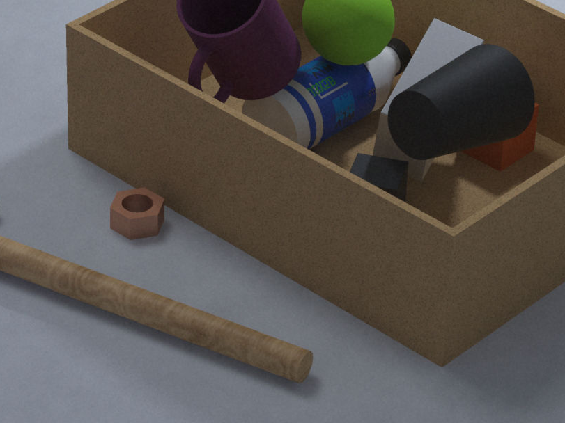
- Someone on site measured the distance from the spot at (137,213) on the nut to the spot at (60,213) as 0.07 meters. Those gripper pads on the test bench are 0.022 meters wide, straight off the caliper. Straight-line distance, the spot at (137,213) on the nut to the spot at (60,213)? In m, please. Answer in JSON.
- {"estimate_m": 0.07}
